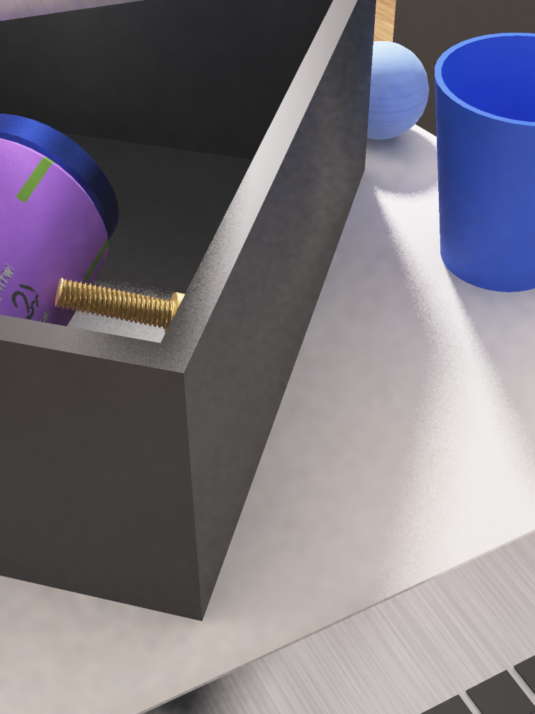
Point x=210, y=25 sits 55.3 centimeters from the camera.
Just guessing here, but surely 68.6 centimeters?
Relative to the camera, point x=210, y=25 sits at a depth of 55.3 centimeters.
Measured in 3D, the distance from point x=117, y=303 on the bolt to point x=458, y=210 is 17.1 centimeters.
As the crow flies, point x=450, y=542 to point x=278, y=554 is 6.5 centimeters.
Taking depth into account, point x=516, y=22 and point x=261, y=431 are 70.9 centimeters apart.
